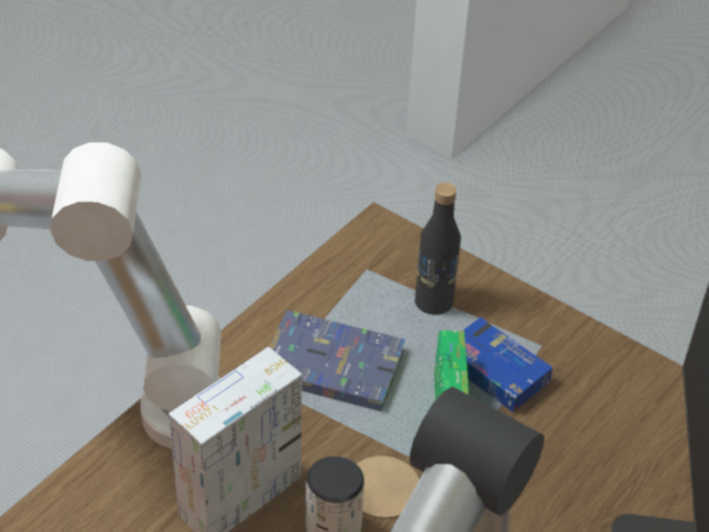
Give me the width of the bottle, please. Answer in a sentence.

The span of the bottle from edge to edge is 0.06 metres.

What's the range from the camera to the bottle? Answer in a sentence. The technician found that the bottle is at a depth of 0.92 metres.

Relative to the camera, the bottle sits at a depth of 0.92 metres.

